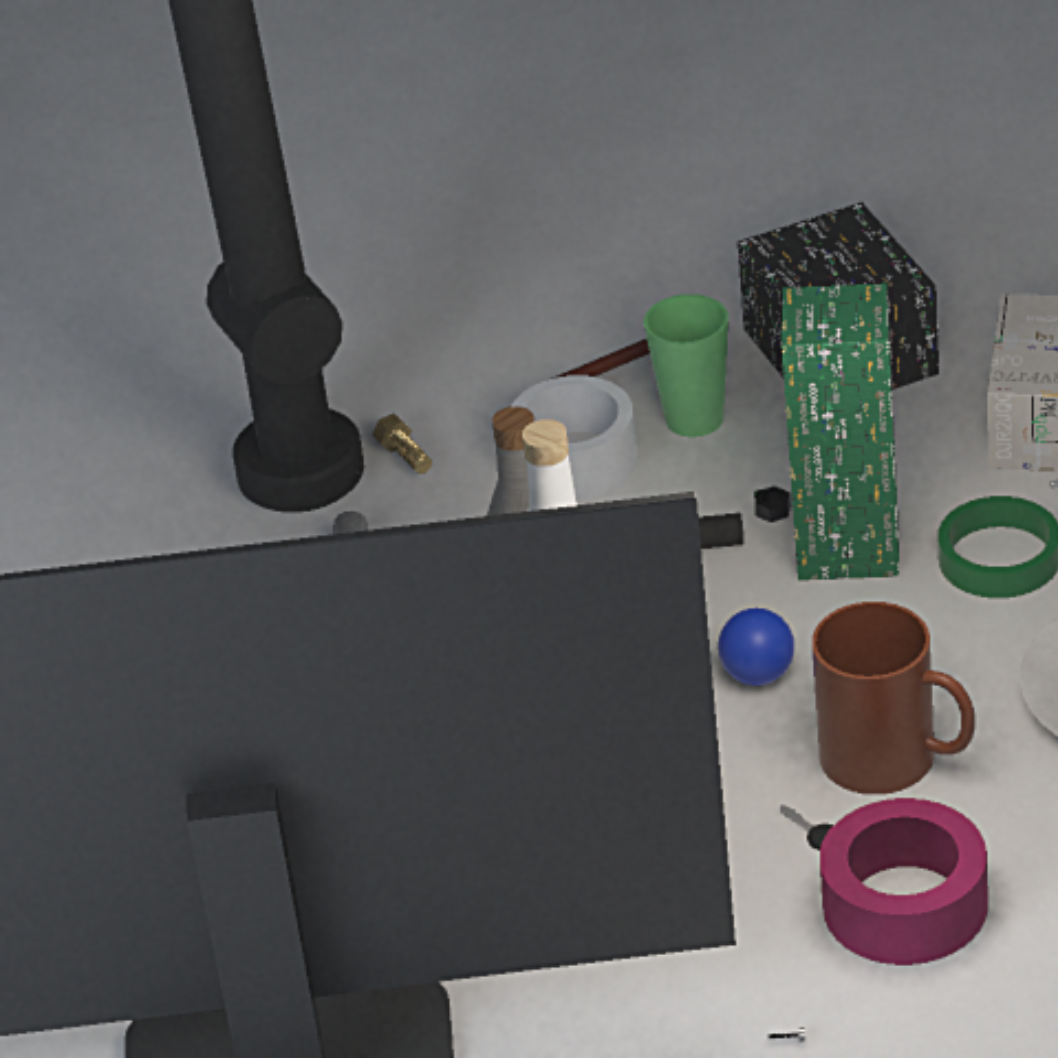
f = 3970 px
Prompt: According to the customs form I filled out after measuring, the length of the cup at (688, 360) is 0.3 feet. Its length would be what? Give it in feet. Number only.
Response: 0.3

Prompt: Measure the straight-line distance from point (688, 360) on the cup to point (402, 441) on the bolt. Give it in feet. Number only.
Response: 0.6

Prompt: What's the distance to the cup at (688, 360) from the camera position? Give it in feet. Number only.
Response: 8.3

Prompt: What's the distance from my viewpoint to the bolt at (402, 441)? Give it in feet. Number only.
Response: 8.4

